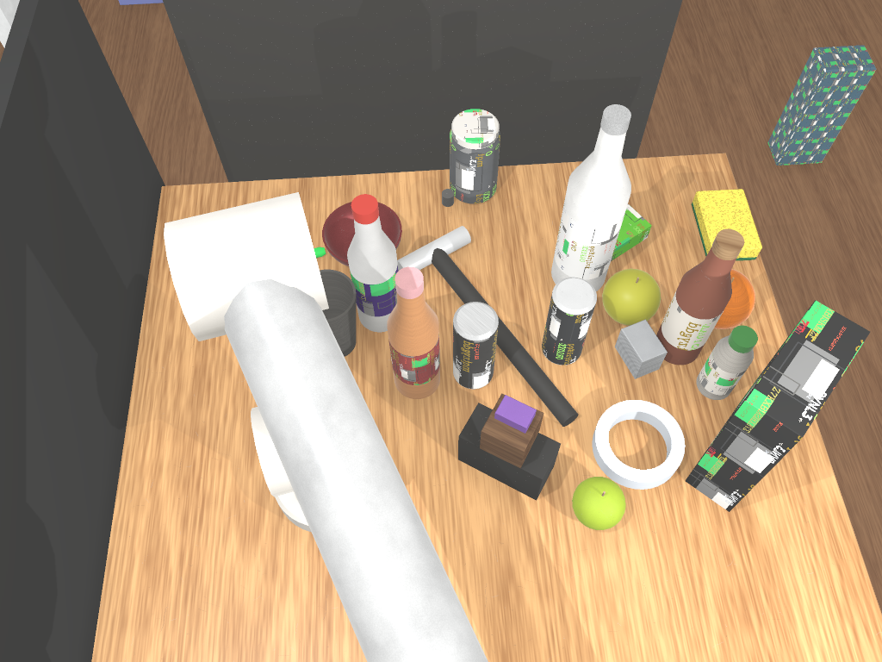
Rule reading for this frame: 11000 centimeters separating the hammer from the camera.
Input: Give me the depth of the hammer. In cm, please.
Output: Roughly 102.7 centimeters. The 11000 centimeters figure must have the wrong number or unit.
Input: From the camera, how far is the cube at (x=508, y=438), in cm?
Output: 84.8 centimeters
